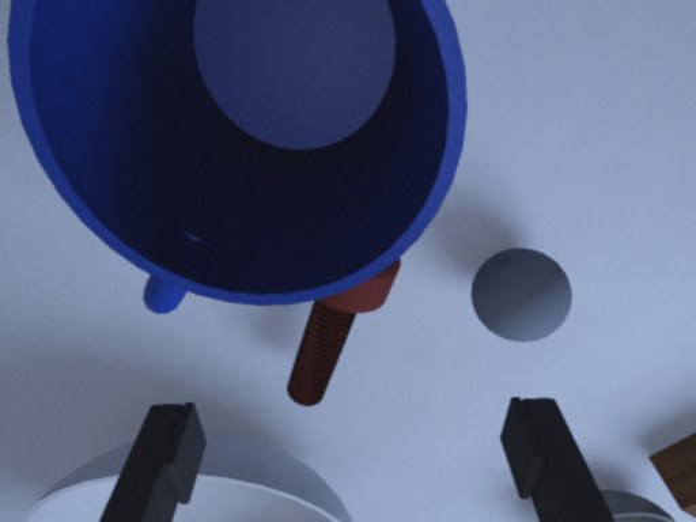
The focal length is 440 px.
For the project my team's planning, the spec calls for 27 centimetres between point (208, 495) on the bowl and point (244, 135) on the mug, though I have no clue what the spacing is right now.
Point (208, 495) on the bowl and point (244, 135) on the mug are 25.9 centimetres apart.
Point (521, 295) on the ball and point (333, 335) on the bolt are 7.8 centimetres apart.
